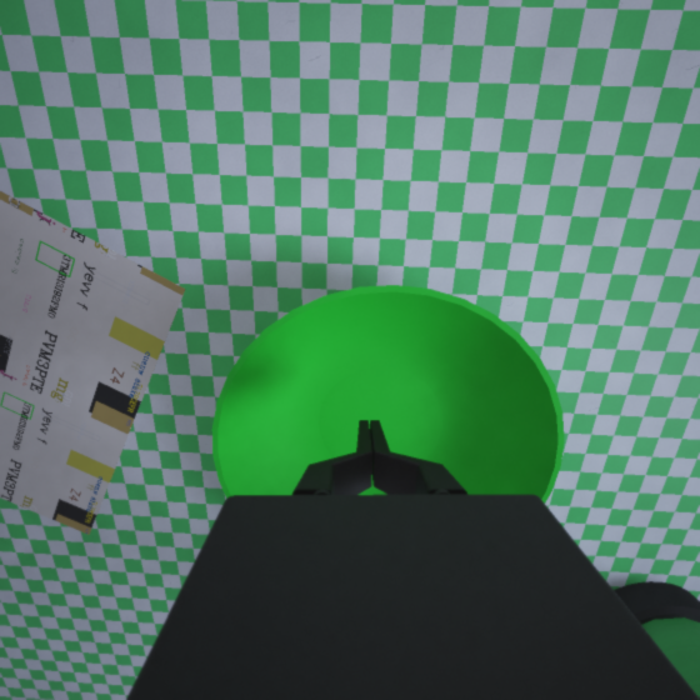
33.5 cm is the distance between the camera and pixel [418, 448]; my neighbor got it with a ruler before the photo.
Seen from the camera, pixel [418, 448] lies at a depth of 33.5 cm.
